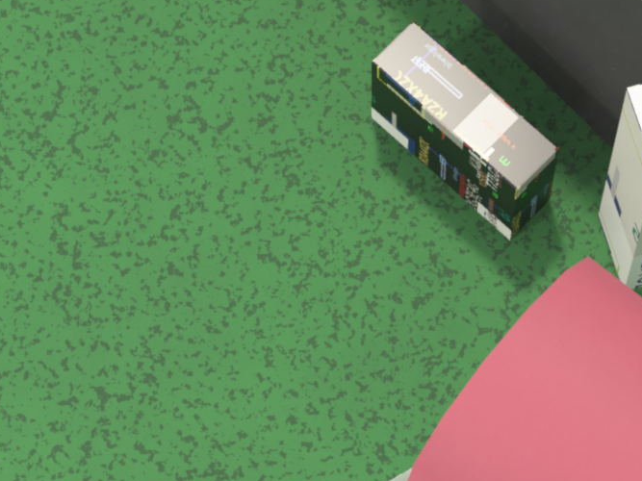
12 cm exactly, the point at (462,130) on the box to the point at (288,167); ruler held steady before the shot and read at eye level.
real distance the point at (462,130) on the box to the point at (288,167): 12 cm.
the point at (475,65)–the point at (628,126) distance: 19 cm.
